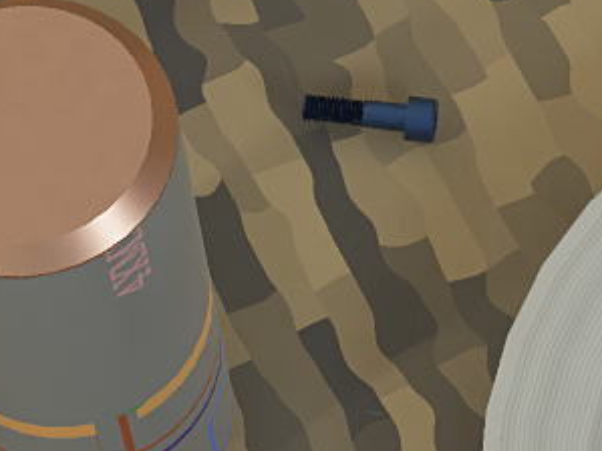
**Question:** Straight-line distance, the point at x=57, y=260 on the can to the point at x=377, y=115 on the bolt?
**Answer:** 0.159 meters.

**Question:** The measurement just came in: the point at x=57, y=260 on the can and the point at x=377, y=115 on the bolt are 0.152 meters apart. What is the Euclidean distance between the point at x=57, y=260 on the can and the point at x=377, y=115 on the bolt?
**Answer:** 0.152 meters.

